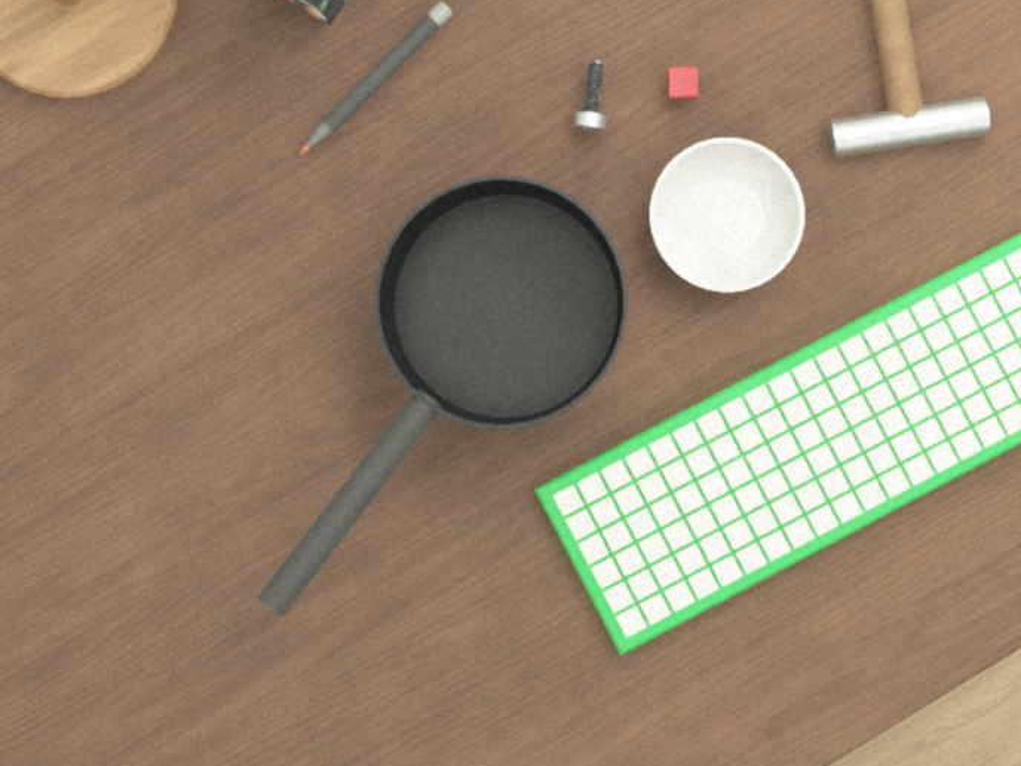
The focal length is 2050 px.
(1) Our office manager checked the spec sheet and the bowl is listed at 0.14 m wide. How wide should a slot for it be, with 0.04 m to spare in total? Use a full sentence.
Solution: Going by the figure you gave, it's 0.18 m.
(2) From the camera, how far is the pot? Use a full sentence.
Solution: The distance between the lens and the pot is 1.91 m.
